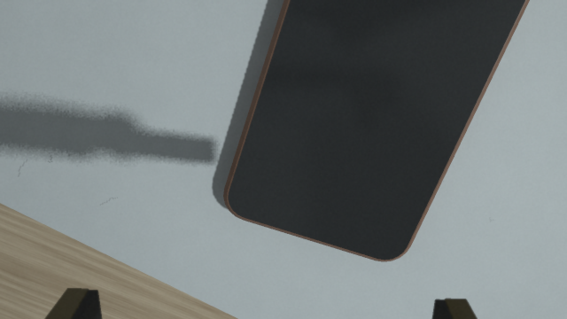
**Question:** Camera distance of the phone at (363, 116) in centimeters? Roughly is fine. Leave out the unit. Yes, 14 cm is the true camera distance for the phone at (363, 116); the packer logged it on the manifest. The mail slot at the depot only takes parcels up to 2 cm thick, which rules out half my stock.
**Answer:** 14

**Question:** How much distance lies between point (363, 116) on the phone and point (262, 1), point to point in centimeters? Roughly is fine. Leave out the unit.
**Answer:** 4

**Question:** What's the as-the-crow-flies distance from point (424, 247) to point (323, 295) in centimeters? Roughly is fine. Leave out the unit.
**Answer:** 4

